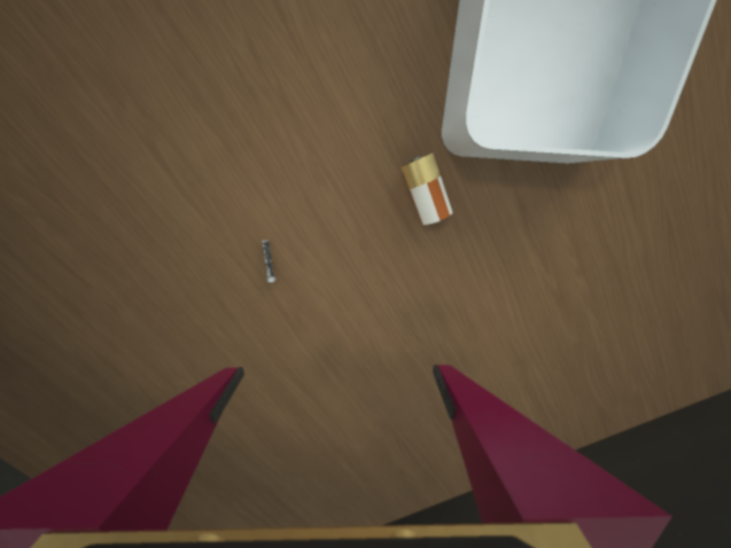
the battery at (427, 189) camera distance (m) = 0.2
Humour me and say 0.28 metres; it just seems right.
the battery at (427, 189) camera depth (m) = 0.2
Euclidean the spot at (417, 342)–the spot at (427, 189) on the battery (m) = 0.16
